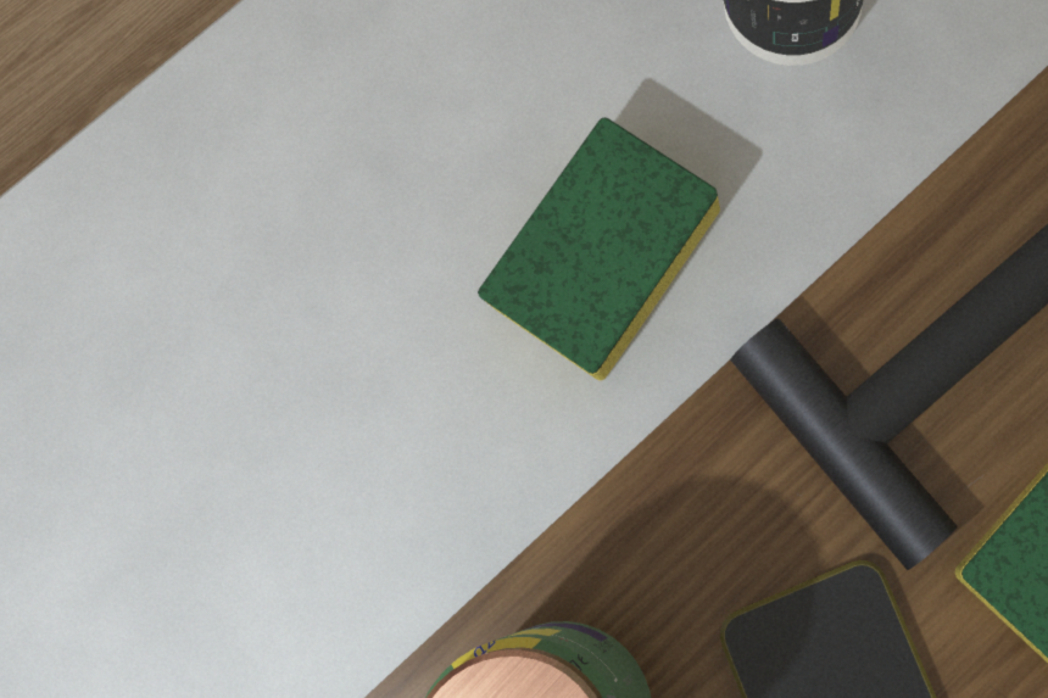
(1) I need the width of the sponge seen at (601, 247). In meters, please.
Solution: 0.063 m
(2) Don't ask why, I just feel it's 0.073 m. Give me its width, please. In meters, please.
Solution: 0.063 m
